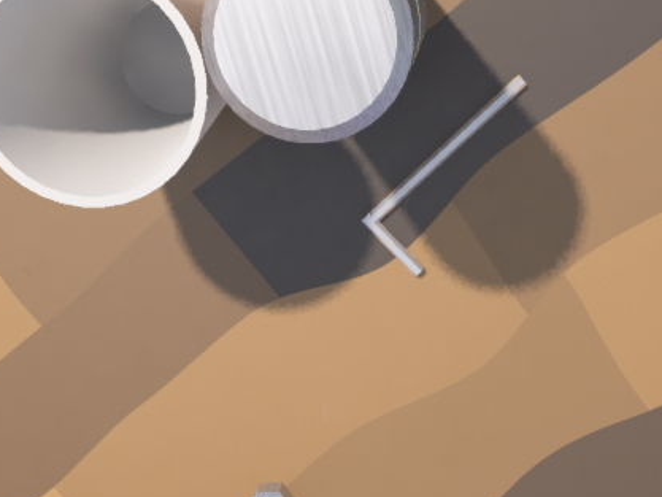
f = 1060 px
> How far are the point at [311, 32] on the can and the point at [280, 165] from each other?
14.9 cm
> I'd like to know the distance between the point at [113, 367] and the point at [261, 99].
20.2 cm
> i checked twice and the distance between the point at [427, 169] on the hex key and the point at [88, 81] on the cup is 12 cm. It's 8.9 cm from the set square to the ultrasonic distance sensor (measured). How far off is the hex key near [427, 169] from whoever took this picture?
38.1 cm
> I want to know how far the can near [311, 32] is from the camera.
25 cm
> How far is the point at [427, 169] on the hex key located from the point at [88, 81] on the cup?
12 cm
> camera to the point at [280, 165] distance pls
39.1 cm
